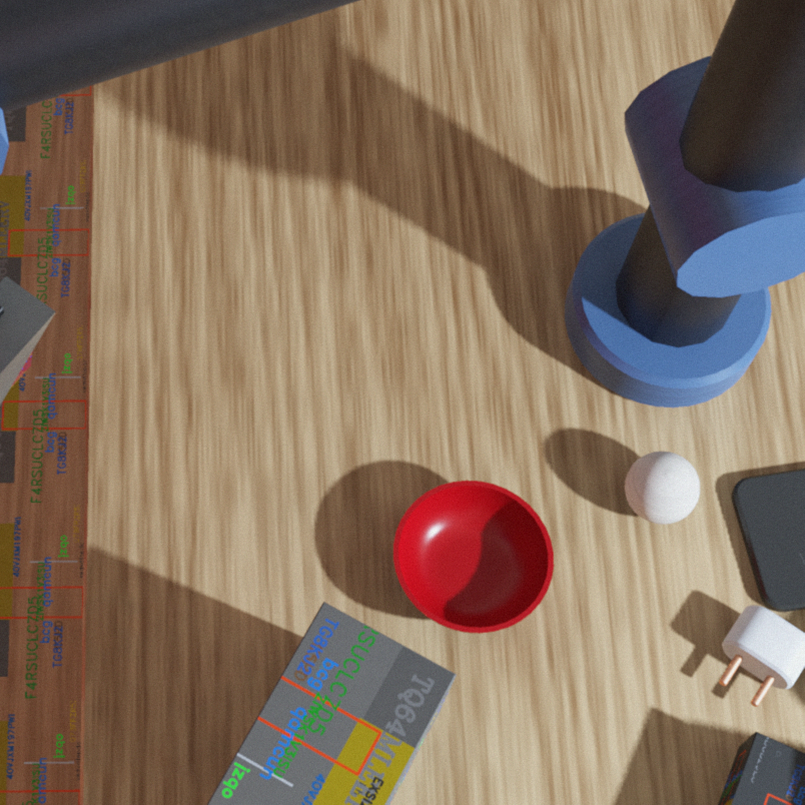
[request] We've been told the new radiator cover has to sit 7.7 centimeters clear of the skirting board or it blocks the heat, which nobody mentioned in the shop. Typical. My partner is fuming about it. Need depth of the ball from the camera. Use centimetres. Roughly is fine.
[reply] about 103 centimeters
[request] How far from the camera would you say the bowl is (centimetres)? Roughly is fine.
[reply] about 105 centimeters
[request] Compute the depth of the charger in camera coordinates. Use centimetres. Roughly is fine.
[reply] about 101 centimeters
